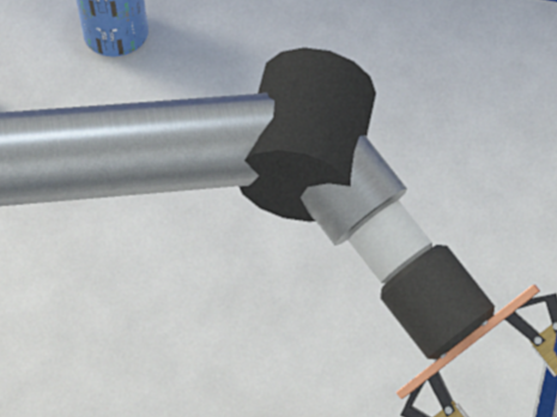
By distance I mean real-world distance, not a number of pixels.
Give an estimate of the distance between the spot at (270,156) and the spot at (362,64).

Approximately 55.2 cm

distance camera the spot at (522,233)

Approximately 153.5 cm

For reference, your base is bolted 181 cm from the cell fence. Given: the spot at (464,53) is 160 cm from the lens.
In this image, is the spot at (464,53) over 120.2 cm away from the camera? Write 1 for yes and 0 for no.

1

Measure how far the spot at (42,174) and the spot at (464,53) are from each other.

Approximately 63.5 cm

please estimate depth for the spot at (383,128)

Approximately 155.4 cm

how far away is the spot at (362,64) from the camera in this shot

Approximately 159.7 cm

